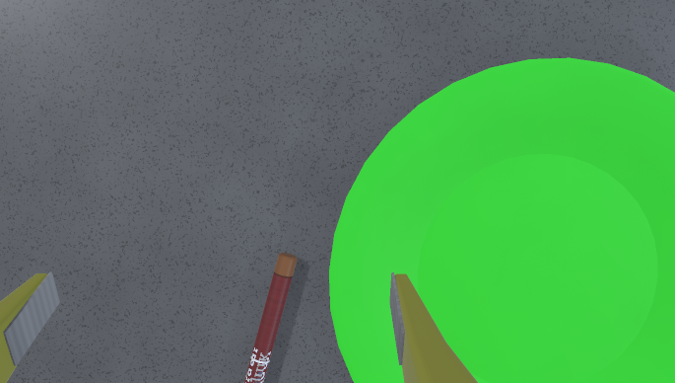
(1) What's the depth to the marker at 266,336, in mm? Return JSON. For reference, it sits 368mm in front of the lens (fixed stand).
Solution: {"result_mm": 368}
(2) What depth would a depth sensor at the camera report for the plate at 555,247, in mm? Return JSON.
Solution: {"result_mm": 373}
